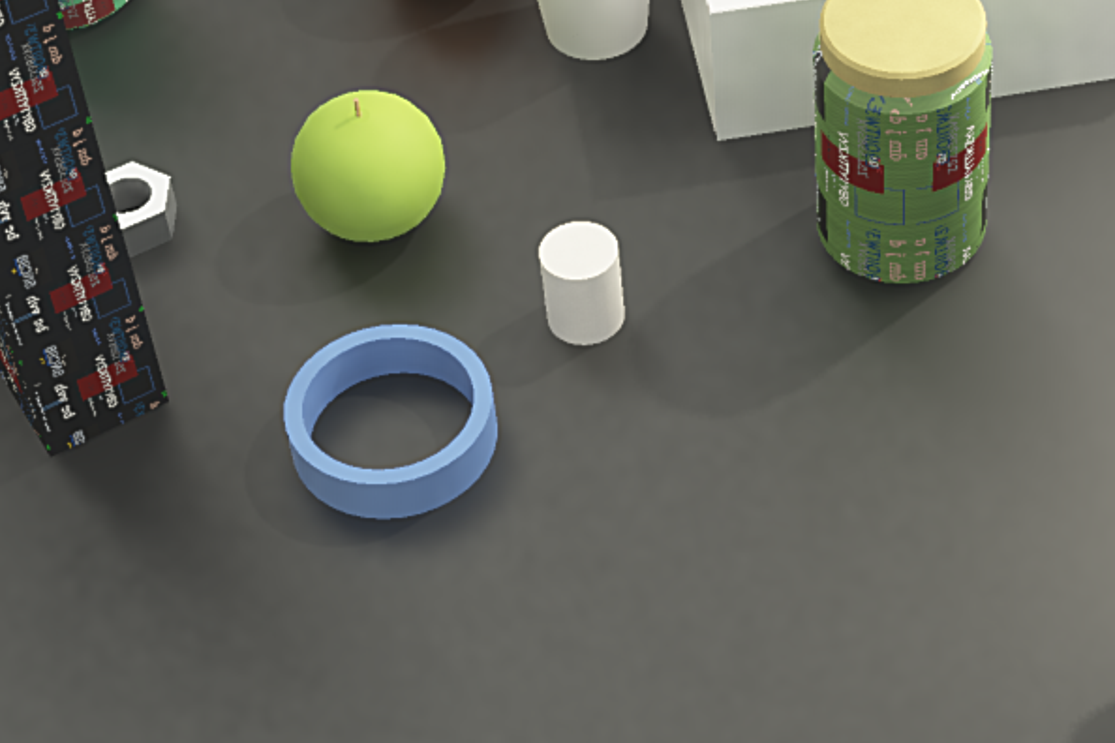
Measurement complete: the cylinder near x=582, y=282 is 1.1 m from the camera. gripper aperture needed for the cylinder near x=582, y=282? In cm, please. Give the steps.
Depth ≈ 110.0 cm (from the question)
Endpoints: (545, 288), (620, 278)
Apparent size = sqrt((620 - 545)^2 + (288 - 278)^2) = 76 px
Focal length ≈ 2940 px
Actual size = depth * apparent size / focal length = 110.0 * 76 / 2940 = 2.8 cm
